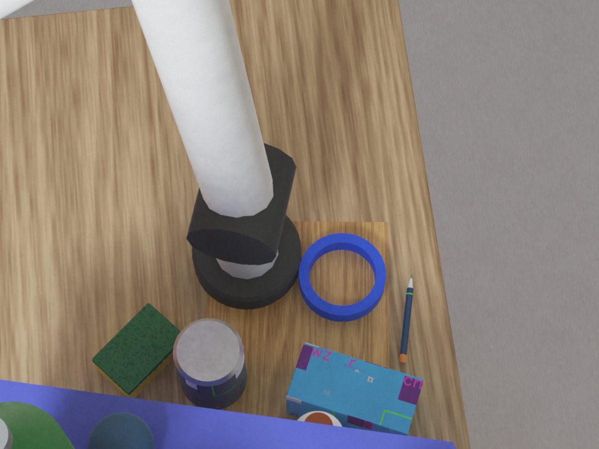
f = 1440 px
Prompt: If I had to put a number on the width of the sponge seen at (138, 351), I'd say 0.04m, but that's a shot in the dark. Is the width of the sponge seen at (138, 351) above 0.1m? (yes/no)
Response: no

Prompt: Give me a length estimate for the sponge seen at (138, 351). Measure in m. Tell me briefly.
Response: It measures roughly 0.09m.

